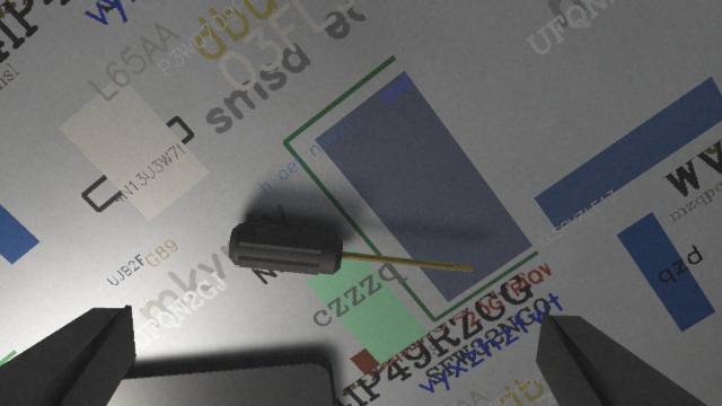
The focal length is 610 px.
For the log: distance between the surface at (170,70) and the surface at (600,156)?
About 0.202m.
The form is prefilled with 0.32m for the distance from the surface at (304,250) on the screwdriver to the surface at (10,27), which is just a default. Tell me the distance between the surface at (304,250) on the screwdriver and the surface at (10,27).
About 0.158m.
